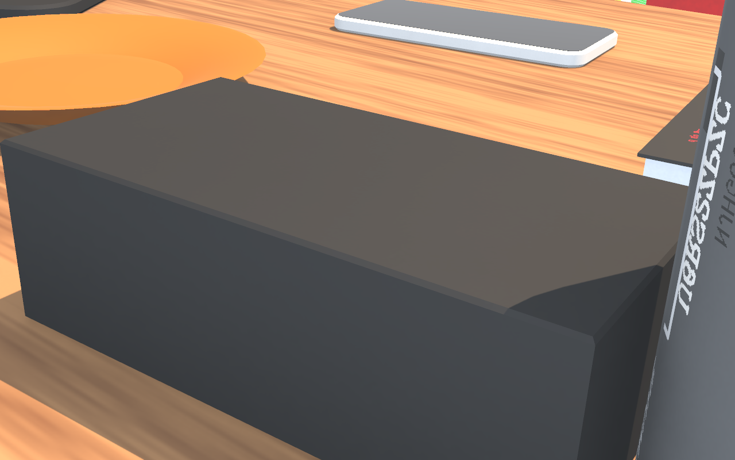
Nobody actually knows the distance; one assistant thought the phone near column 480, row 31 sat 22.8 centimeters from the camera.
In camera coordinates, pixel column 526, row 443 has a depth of 13.6 centimeters.
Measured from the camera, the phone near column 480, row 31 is 47.4 centimeters away.
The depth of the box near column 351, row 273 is 14.5 centimeters.
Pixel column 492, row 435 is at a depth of 14 centimeters.
